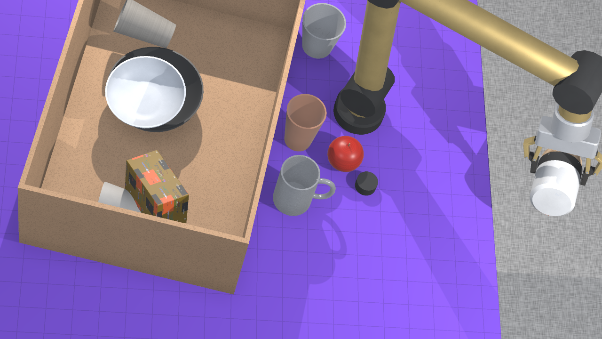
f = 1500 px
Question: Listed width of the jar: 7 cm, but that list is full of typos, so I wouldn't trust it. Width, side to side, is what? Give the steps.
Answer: Depth ≈ 275.4 cm
Endpoints: (534, 178), (578, 189)
Span in the image = √((578 − 534)² + (189 − 178)²) = 45 px
Physical span = depth × span in the image ÷ focal length = 275.4 × 45 ÷ 1500 = 8.3 cm
